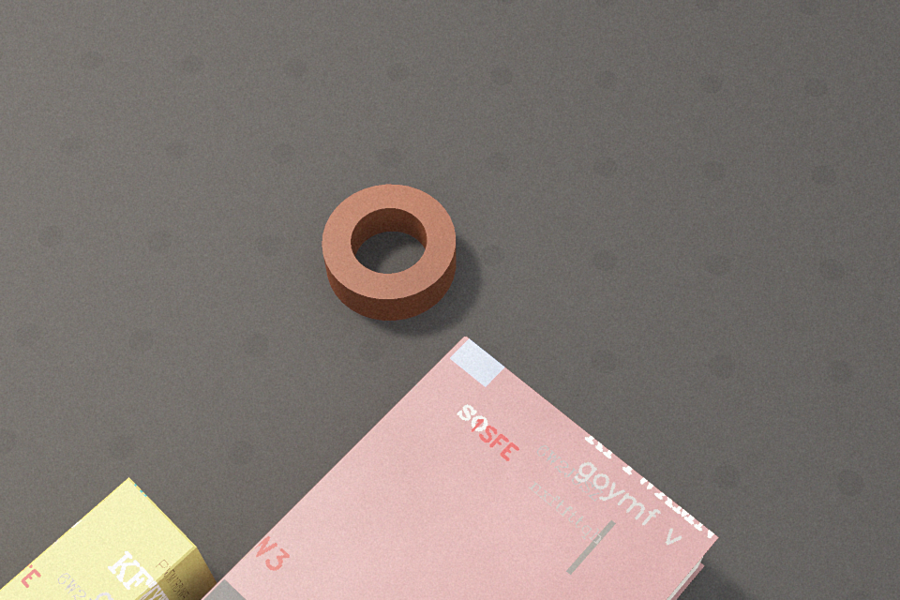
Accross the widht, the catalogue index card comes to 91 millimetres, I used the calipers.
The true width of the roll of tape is 55 millimetres.
